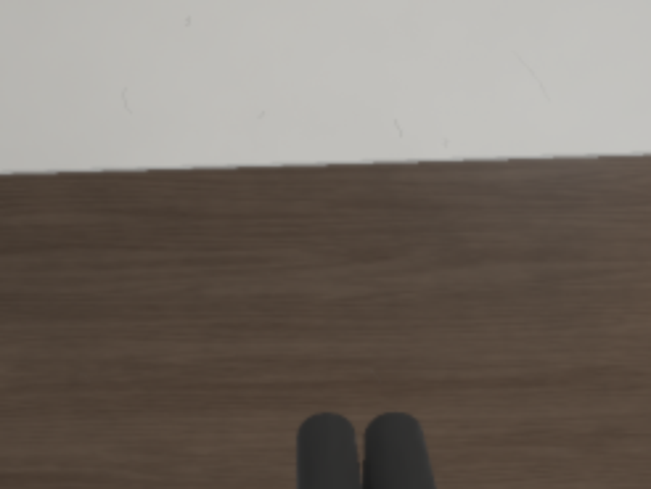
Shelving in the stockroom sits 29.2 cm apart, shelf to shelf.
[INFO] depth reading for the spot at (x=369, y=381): 115.1 cm
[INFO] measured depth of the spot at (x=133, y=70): 34.8 cm
